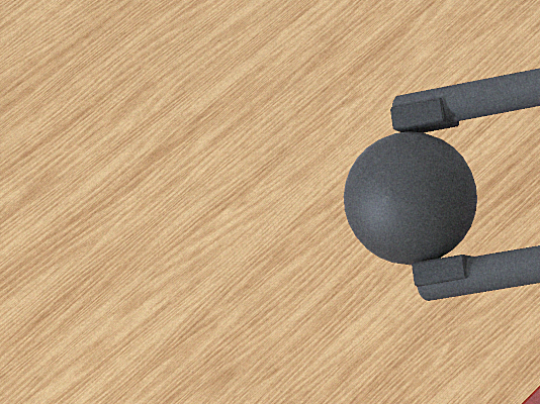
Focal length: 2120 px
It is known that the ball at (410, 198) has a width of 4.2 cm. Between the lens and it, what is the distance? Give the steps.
Real size = 4.2 cm, as given
Opposite edges: (346, 213), (474, 181)
Apparent size = sqrt((474 - 346)^2 + (213 - 181)^2) = 132 px
Depth = focal length * real size / apparent size = 2120 * 4.2 / 132 = 67.5 cm
